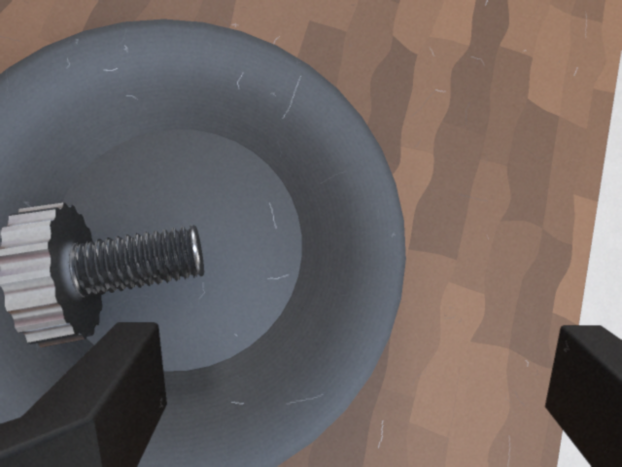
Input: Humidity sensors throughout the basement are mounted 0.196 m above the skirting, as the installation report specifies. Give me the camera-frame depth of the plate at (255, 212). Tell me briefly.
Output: I'd say 0.153 m.
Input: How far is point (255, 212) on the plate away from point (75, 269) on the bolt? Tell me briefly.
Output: It's about 0.06 m.
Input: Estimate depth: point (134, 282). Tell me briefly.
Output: Looks like 0.121 m.
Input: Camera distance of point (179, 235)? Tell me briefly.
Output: Roughly 0.123 m from the viewpoint.
